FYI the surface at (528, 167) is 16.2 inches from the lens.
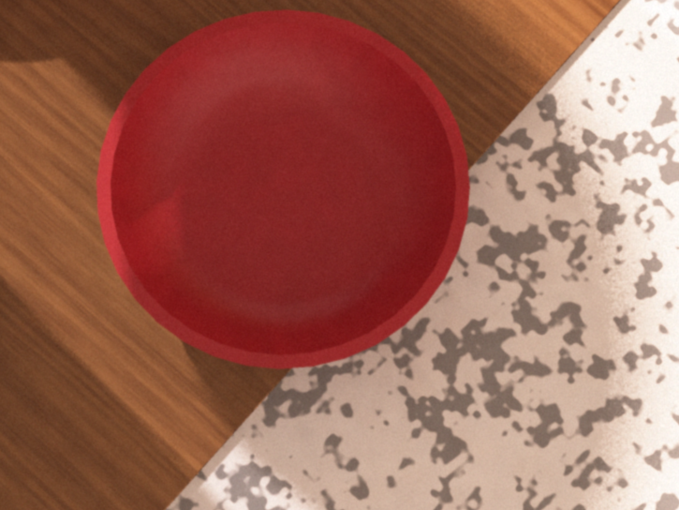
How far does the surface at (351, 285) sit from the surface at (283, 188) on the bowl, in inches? 1.1 inches.
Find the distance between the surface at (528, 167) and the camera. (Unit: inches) 16.2 inches.
